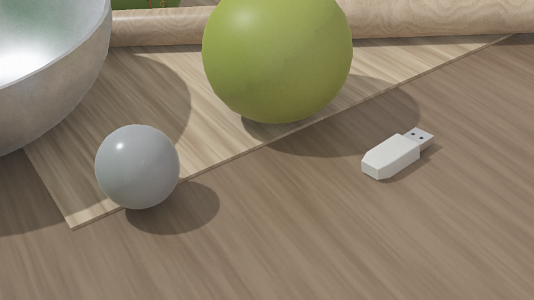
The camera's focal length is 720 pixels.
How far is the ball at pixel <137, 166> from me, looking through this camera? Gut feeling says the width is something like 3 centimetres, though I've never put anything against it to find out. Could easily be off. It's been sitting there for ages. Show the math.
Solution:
Real size ≈ 3.9 cm
Endpoints: (107, 196), (167, 136)
Size in pixels = sqrt((167 - 107)^2 + (196 - 136)^2) = 85 px
Distance from the camera = focal length * real size / size in pixels = 720 * 3.9 / 85 = 33.0 cm
